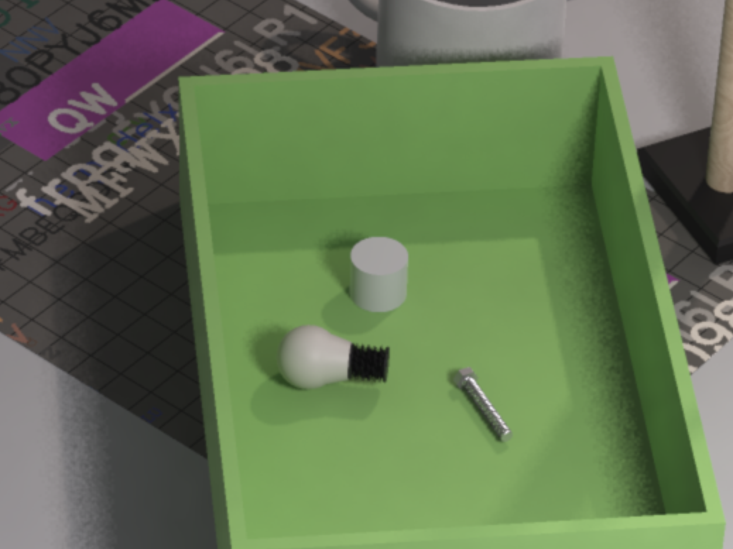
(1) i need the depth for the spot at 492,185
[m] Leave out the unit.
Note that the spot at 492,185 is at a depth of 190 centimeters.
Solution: 1.9
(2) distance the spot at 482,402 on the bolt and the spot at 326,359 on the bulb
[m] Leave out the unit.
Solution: 0.07
